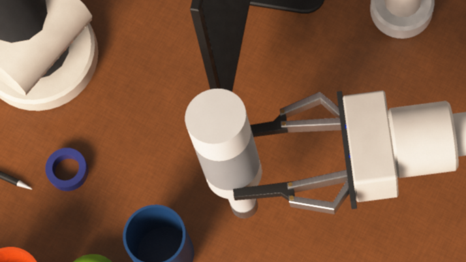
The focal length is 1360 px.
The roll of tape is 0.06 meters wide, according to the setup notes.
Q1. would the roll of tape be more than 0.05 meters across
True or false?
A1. true

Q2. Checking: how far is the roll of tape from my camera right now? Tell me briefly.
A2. Seen from the camera, the roll of tape lies at a depth of 2.06 meters.

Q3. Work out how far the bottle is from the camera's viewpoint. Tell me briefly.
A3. The bottle is at a depth of 1.67 meters.

